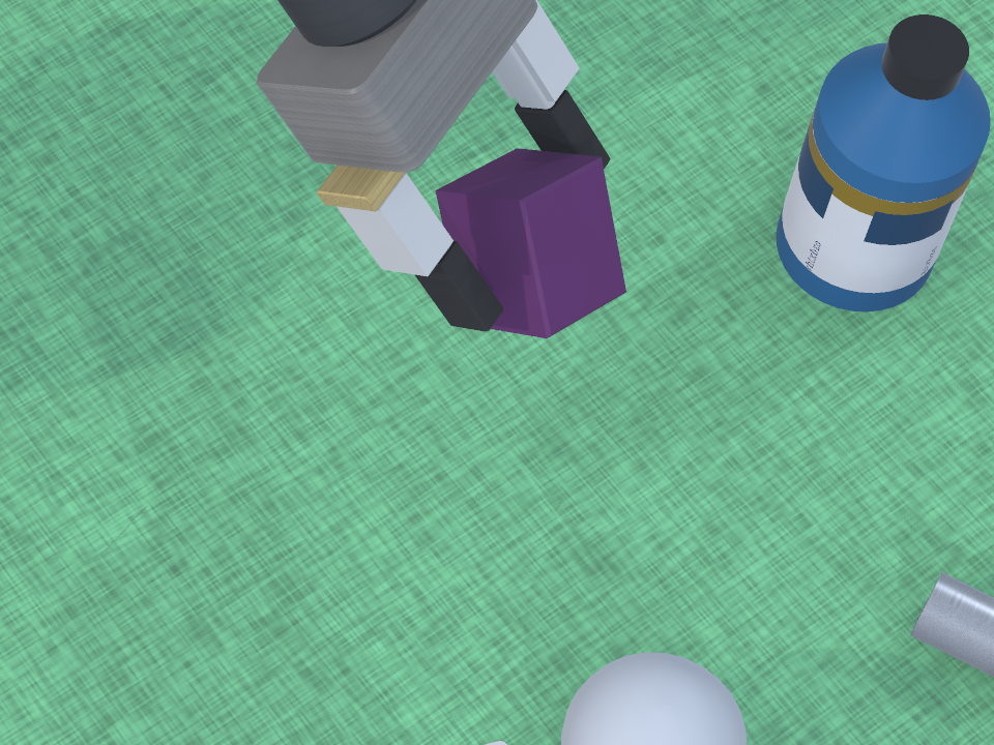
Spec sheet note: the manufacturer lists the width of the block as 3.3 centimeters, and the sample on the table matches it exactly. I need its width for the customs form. 3.3 centimeters
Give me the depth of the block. Approximately 58.9 centimeters
